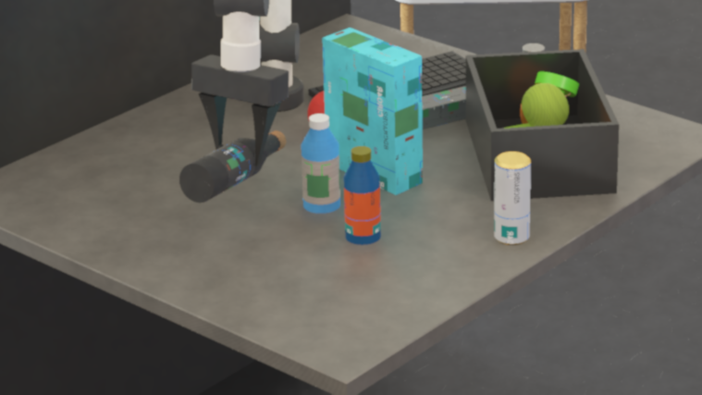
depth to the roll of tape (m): 3.39
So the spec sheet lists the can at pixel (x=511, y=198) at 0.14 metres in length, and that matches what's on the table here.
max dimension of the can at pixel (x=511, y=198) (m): 0.14
